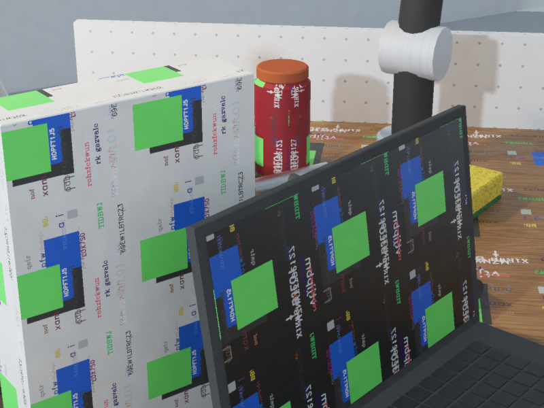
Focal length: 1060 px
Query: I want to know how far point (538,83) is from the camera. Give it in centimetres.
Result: 147.1cm.
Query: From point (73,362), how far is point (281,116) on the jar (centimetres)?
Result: 59.7cm.
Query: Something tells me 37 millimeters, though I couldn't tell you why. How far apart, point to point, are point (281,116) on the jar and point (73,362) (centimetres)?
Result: 59.7cm.
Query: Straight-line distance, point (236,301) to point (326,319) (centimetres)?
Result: 10.4cm.
